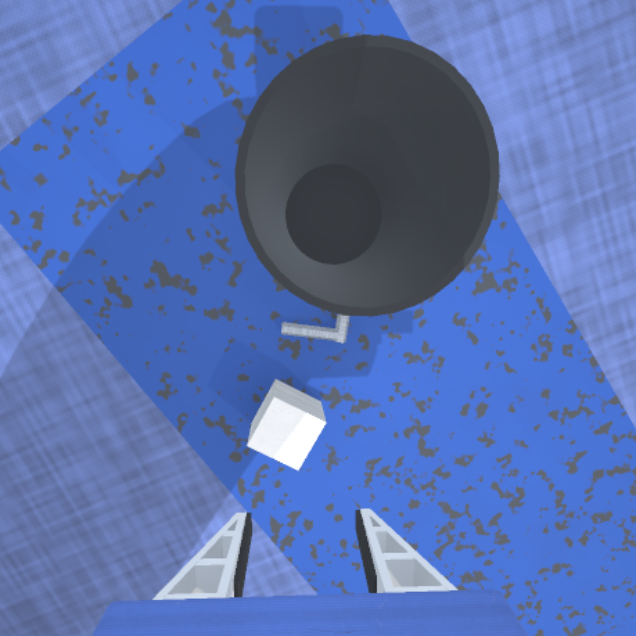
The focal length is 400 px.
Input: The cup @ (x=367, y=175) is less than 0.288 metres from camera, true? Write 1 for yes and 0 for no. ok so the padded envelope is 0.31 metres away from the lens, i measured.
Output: 1.
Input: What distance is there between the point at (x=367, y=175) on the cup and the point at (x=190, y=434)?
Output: 0.179 metres.
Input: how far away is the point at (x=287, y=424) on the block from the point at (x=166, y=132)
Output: 0.165 metres.
